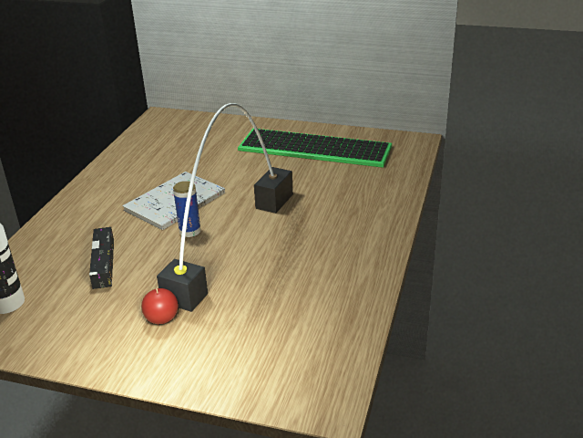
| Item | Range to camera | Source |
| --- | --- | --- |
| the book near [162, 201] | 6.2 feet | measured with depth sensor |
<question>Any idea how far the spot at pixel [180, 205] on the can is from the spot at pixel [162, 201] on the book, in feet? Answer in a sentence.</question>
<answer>It comes to 0.6 feet.</answer>
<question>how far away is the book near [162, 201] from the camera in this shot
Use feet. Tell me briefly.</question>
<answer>6.2 feet.</answer>
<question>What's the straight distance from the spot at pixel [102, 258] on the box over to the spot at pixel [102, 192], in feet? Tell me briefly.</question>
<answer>1.2 feet</answer>
